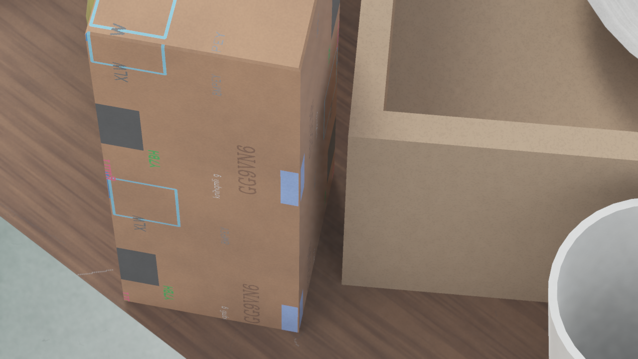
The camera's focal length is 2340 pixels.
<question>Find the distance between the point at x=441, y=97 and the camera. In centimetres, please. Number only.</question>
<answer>96.1</answer>
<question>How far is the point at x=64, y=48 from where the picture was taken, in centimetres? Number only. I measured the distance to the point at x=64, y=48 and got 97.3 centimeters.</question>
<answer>97.3</answer>
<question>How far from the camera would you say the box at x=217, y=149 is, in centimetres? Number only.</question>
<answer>79.3</answer>
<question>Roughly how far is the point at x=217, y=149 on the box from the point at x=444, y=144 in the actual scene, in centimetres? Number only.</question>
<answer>8.2</answer>
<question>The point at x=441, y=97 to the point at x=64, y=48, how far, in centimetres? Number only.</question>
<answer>15.8</answer>
